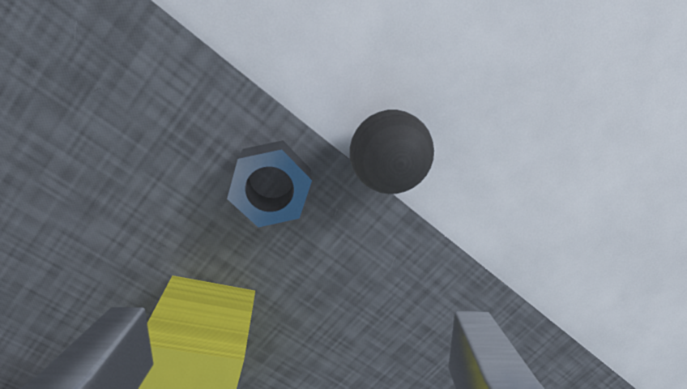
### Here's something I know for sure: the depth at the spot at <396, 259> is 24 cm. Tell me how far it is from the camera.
24 cm.

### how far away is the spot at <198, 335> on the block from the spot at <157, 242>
5.9 cm.

